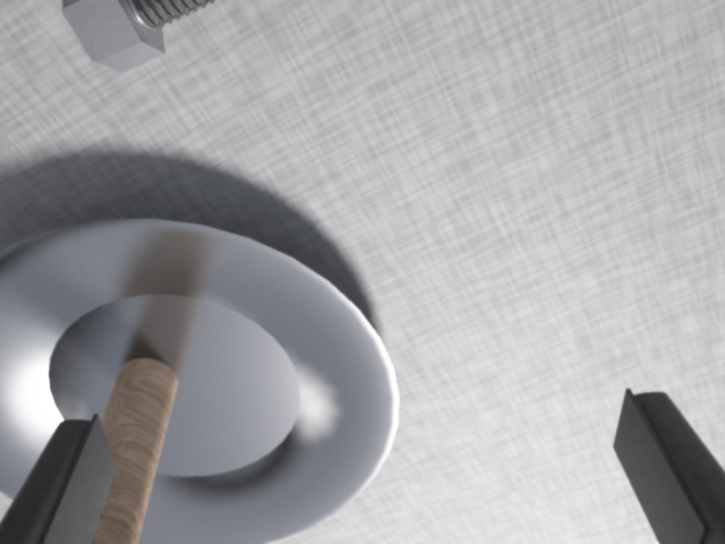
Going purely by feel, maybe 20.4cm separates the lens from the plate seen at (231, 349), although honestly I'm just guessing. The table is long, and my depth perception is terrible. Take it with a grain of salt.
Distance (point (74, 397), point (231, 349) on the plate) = 7cm
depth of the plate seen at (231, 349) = 25.4cm
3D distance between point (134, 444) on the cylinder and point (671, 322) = 20.5cm
